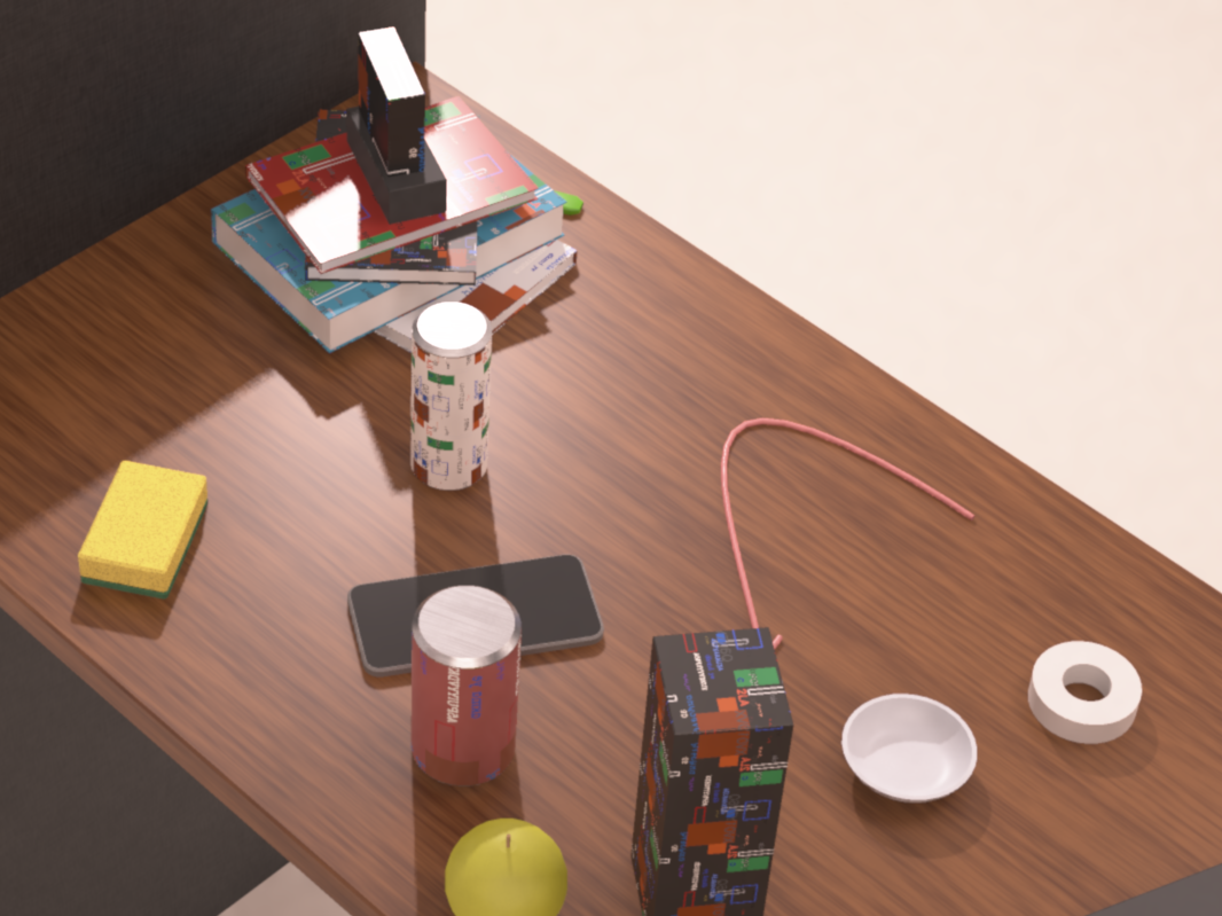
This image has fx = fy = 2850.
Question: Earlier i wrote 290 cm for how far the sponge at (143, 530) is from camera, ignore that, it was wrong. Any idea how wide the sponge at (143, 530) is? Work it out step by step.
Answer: Distance from the camera ≈ 189.3 cm
Endpoints: (98, 510), (188, 548)
Span in the image = sqrt((188 - 98)^2 + (548 - 510)^2) = 98 px
Physical span = distance from the camera * span in the image / focal length = 189.3 * 98 / 2850 = 6.5 cm
